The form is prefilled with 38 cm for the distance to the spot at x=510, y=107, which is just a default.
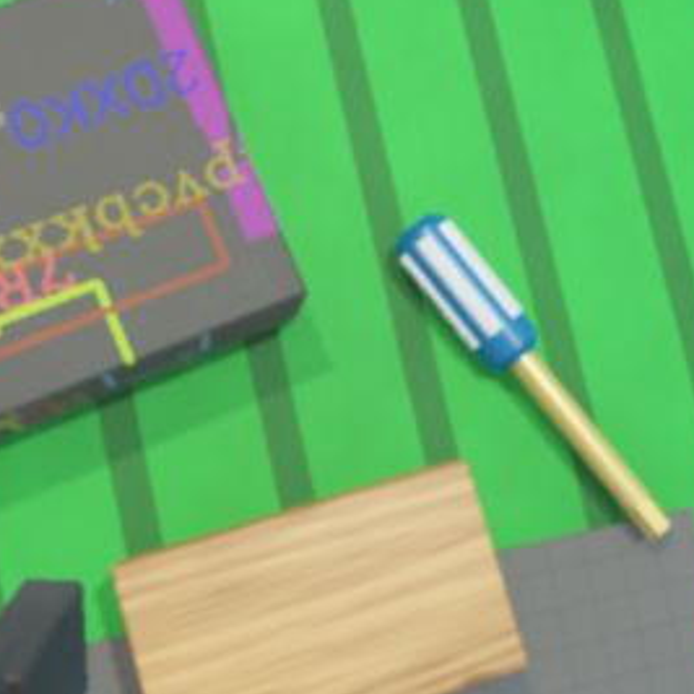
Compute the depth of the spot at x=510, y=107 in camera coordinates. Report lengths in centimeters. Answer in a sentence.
It's about 33.2 cm away.
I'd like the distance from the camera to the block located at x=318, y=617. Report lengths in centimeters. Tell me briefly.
Roughly 25.7 cm from the viewpoint.
